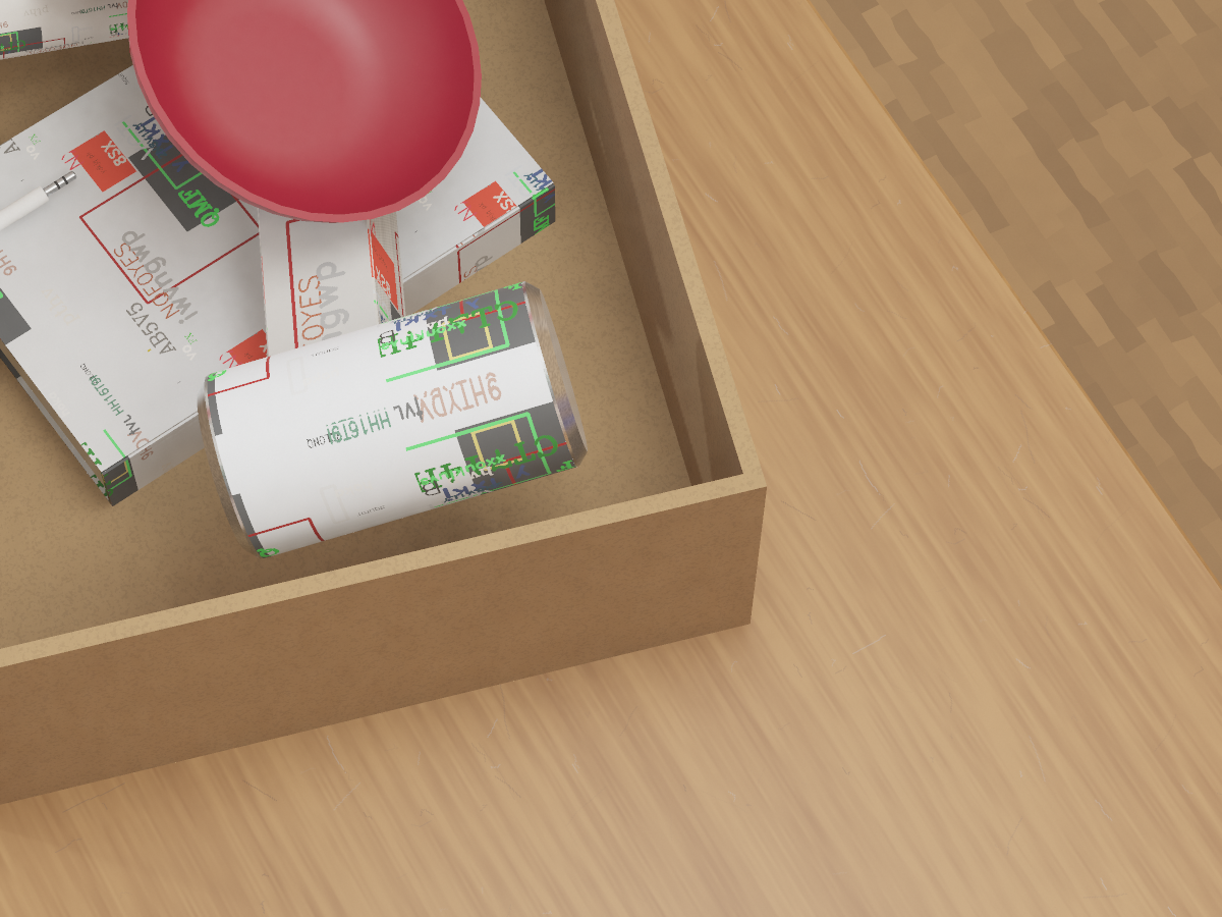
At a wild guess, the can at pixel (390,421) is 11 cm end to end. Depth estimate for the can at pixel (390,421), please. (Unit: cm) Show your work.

Real size ≈ 12.3 cm
Opposite edges: (212, 473), (566, 369)
Size in the image = √((566 - 212)² + (473 - 369)²) = 369 px
Focal length ≈ 3330 px
Depth = focal length · real size / size in the image = 3330 · 12.3 / 369 = 111.0 cm
